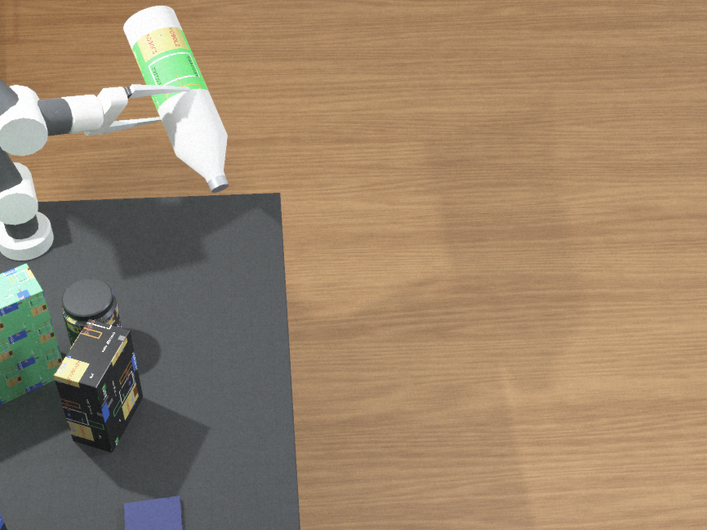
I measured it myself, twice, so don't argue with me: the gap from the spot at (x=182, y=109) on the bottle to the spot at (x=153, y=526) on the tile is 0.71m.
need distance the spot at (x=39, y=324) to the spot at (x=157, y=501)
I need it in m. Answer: 0.34
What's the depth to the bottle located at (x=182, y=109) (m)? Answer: 1.85
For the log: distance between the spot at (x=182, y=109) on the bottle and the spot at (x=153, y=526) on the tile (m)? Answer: 0.71
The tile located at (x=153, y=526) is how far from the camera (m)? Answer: 1.62
